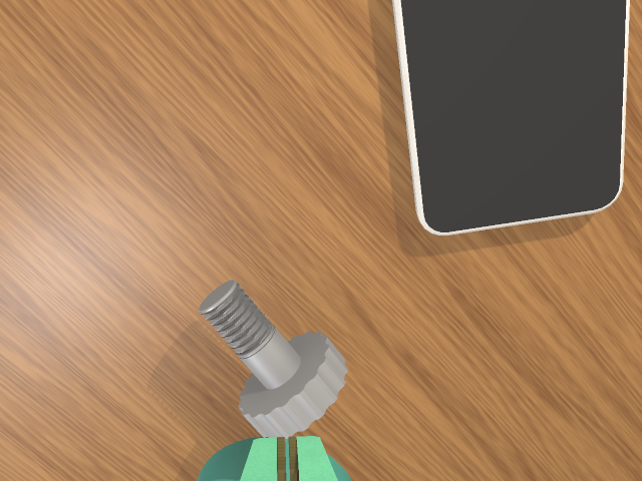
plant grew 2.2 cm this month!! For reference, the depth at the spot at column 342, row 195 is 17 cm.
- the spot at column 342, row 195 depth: 17 cm
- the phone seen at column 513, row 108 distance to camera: 15 cm
